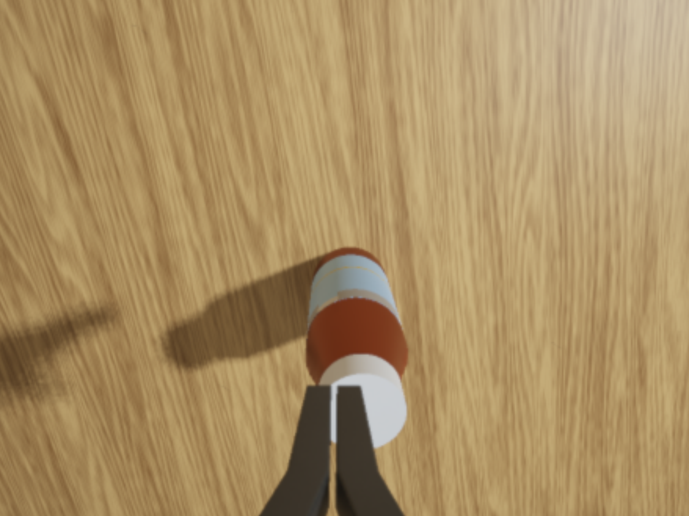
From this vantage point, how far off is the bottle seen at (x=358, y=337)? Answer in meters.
0.182m.
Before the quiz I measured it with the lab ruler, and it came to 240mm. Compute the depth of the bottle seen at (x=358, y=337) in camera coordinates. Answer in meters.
0.24m.
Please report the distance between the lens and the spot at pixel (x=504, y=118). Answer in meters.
0.338m.
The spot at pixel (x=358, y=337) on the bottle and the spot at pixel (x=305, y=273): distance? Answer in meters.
0.137m.
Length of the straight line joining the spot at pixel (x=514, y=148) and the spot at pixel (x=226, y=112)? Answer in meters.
0.201m.
